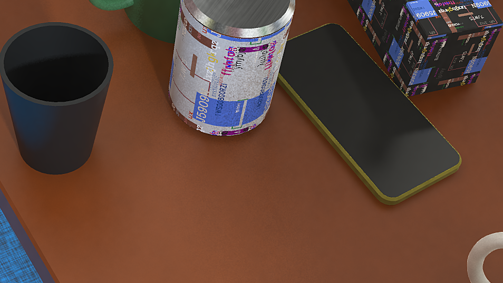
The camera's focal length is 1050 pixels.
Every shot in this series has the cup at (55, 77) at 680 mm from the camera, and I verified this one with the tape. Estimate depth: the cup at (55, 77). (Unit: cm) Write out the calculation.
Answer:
Depth ≈ 68.0 cm (from the question)
No estimate is needed, so the answer is 68.0 cm.
